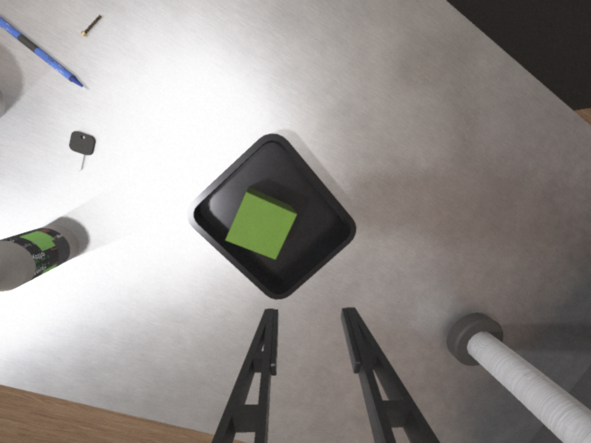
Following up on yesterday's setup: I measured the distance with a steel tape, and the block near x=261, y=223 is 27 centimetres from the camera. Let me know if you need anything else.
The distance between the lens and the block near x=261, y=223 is 27 centimetres.
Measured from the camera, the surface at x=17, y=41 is 25 centimetres away.
